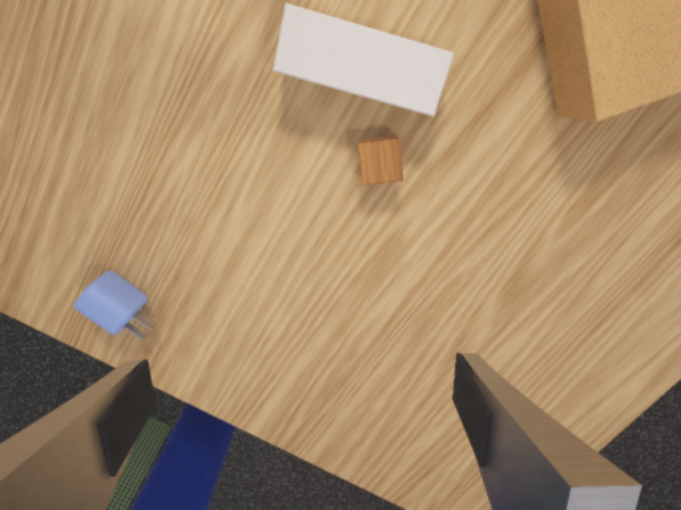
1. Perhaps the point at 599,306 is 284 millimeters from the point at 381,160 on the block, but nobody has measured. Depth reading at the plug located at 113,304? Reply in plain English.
335 millimeters or so.
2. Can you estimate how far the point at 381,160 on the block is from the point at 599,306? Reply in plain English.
approx 229 millimeters
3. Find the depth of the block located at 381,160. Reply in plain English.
Roughly 296 millimeters.
